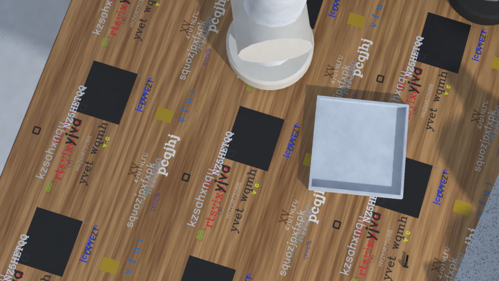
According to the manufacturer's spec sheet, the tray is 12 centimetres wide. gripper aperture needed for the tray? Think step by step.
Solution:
Real size ~ 12.0 cm (your figure)
So the width is 12.0 cm.
